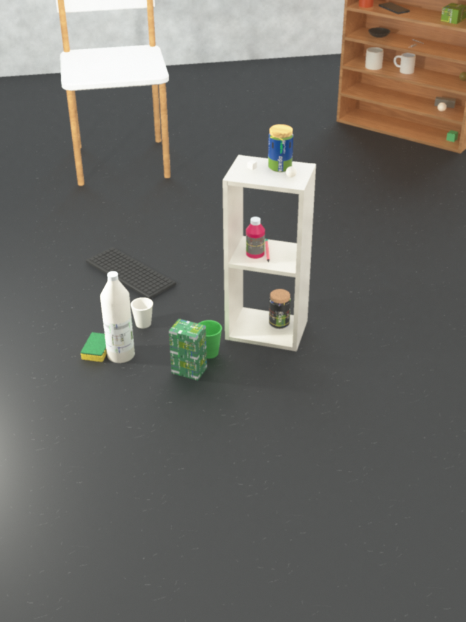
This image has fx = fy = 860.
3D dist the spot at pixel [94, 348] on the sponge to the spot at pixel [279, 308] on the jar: 0.6 metres
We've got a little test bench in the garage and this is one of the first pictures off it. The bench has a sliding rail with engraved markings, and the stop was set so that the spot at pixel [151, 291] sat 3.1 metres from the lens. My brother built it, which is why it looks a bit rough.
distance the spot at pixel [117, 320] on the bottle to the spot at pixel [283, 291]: 0.6 metres
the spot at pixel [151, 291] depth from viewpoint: 3.1 metres
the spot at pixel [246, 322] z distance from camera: 2.9 metres
